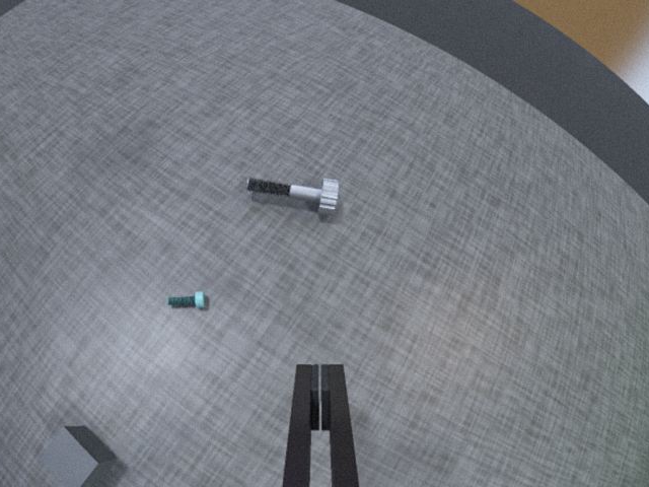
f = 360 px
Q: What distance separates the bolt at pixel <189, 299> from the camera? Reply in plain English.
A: The distance between the lens and the bolt at pixel <189, 299> is 195 mm.
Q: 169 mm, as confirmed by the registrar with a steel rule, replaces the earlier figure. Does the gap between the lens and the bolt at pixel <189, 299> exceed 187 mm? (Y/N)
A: N.
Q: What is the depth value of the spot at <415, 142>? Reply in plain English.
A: Seen from the camera, the spot at <415, 142> lies at a depth of 254 mm.
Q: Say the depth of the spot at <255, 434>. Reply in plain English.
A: The depth at the spot at <255, 434> is 151 mm.
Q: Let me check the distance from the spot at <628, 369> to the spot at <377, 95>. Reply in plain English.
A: The distance from the spot at <628, 369> to the spot at <377, 95> is 305 mm.
